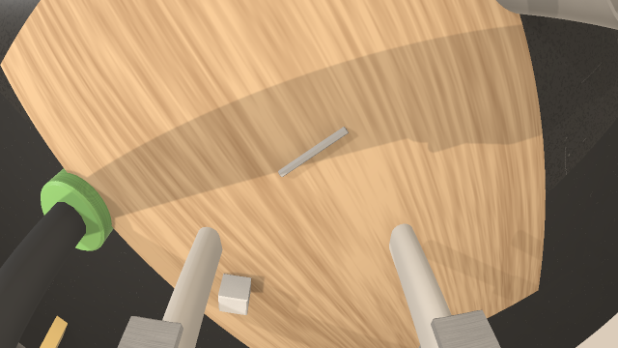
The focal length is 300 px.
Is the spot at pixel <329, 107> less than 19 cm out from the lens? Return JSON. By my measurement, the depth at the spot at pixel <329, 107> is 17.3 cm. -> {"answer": true}
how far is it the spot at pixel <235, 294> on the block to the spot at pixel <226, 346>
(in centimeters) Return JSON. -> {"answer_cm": 126.2}
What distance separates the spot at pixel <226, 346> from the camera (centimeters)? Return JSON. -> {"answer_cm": 121}
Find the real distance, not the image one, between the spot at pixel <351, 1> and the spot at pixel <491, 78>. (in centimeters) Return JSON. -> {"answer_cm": 10.3}
